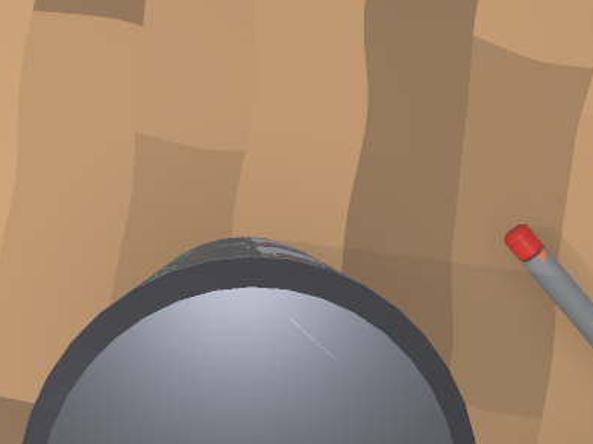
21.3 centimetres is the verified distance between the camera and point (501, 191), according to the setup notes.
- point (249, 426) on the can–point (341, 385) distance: 1.2 centimetres
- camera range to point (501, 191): 21.3 centimetres
